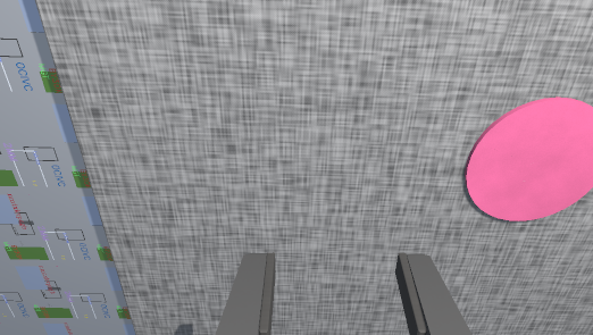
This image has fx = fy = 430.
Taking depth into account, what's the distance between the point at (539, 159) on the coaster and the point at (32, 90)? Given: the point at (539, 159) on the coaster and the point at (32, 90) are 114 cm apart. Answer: 114 cm, going by the figure you gave.
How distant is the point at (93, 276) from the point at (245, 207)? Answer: Straight line: 128 cm.
